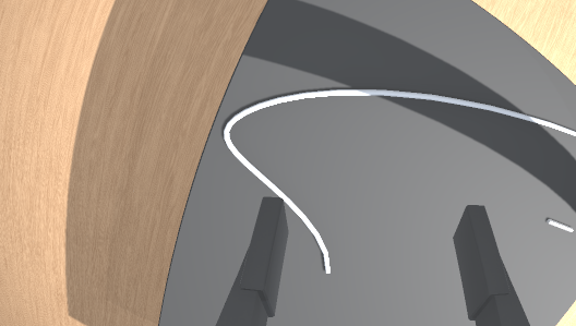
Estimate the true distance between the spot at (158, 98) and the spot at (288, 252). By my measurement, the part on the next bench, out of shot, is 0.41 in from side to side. 30.3 in.
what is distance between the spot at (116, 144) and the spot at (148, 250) 15.3 in.
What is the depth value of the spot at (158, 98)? 37.8 in.
